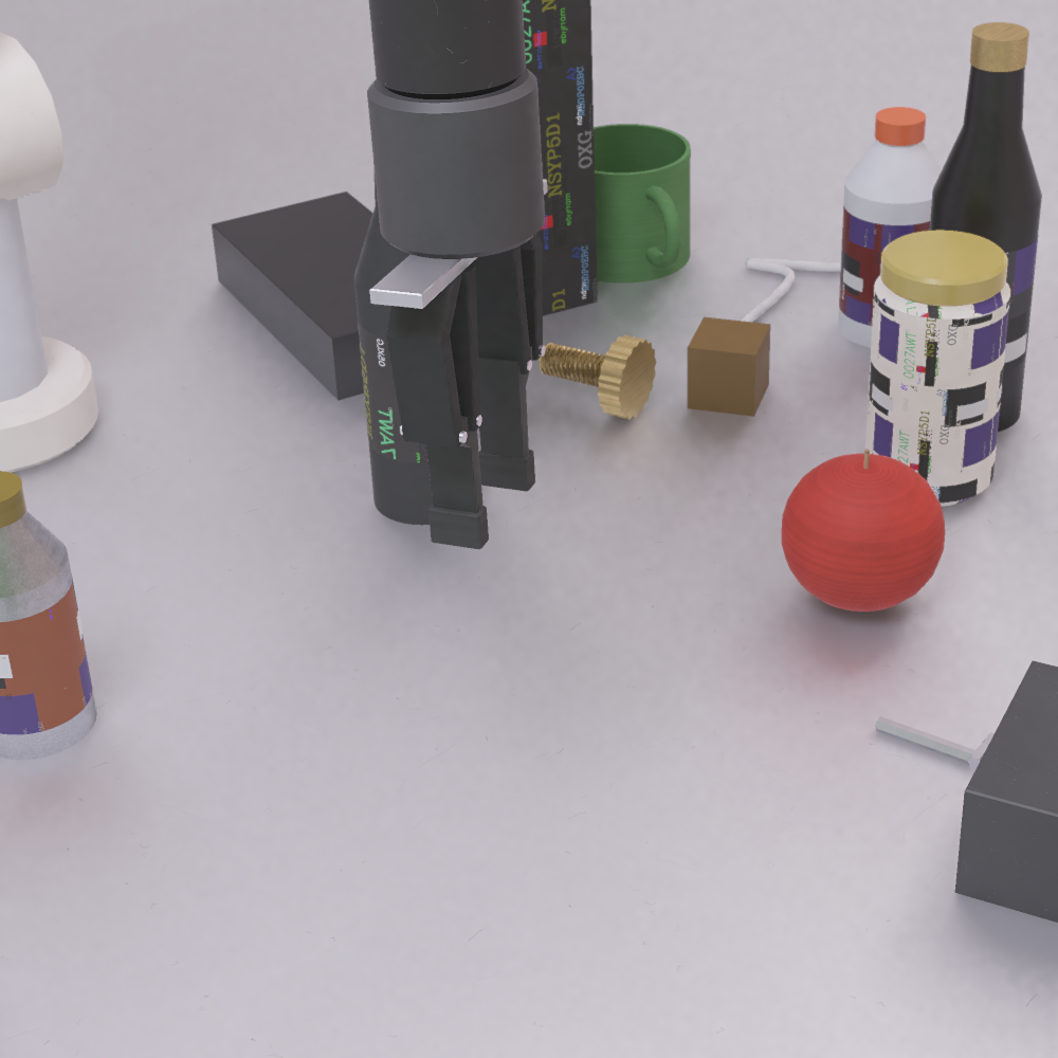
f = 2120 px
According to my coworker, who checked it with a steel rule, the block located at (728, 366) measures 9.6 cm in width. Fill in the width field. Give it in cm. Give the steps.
True size = 9.6 cm (as stated)
So the width is 9.6 cm.
